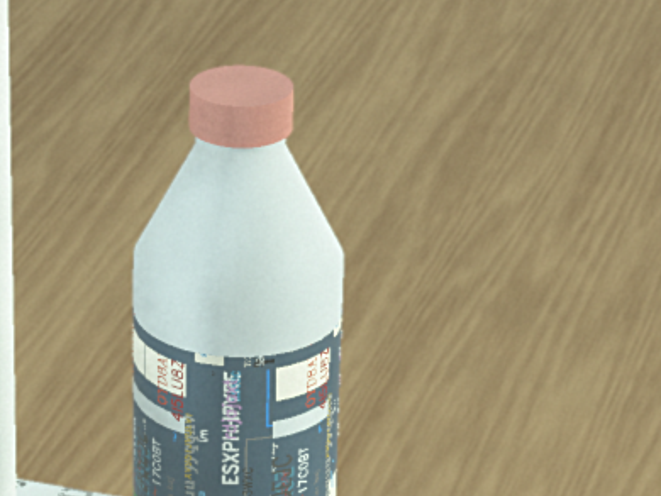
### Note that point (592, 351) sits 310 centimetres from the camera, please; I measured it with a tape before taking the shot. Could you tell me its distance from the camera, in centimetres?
310

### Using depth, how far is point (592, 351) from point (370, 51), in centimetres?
72.5

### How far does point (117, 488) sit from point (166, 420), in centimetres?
163.6

